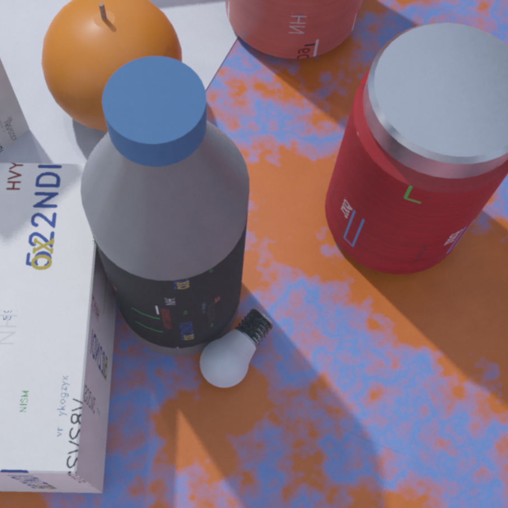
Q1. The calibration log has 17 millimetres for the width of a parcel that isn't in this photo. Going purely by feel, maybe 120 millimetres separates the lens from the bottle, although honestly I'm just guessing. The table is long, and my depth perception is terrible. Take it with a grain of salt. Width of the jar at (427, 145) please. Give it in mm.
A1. 67 millimetres.

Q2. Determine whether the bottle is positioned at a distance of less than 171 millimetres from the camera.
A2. Nope.

